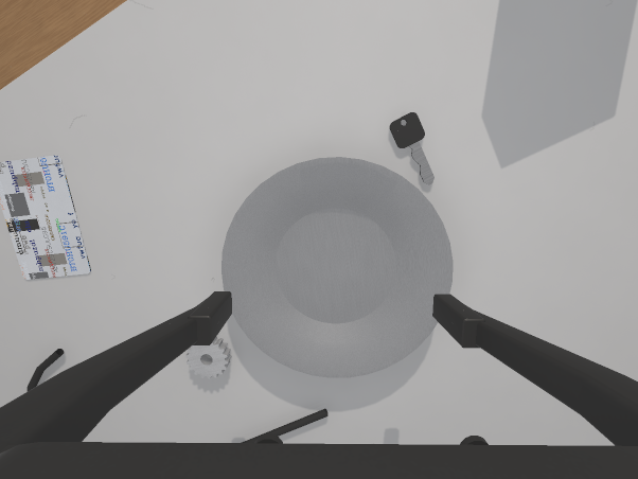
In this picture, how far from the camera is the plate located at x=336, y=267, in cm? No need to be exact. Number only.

23

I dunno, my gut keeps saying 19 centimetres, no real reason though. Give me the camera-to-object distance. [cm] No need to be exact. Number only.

23

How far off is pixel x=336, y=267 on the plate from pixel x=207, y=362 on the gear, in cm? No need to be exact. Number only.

12

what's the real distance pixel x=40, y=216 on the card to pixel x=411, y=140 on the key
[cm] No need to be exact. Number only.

26

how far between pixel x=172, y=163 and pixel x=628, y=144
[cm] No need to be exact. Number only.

29

